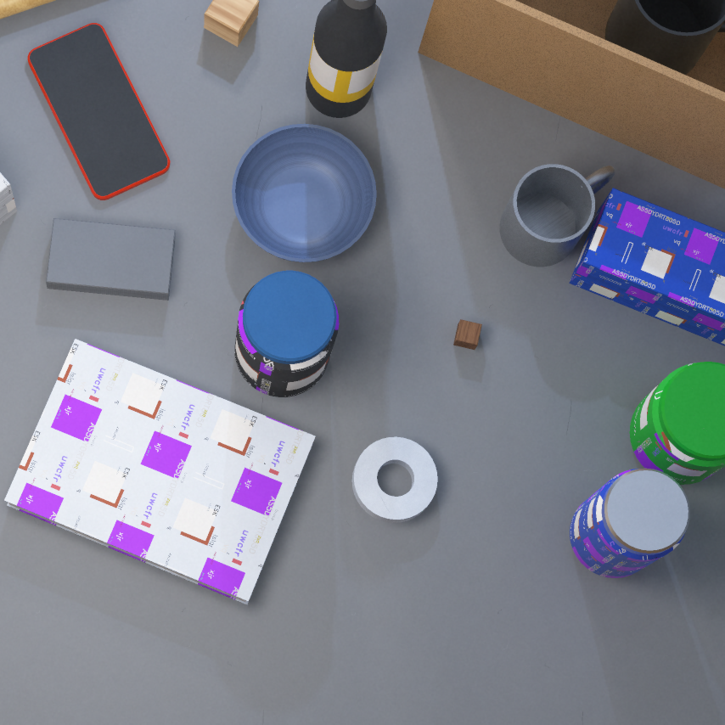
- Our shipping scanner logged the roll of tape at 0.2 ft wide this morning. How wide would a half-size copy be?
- 0.1 ft
